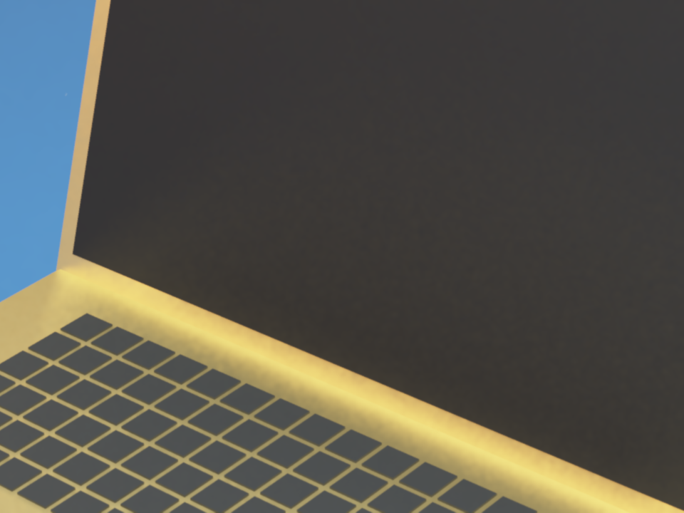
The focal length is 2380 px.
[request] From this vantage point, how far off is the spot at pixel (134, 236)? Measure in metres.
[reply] Around 1.042 metres.
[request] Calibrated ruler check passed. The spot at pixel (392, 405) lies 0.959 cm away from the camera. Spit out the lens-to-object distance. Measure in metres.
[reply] It looks closer to 0.959 metres, so I'd double-check that 0.959 cm.
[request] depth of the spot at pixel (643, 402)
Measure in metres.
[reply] Around 0.883 metres.
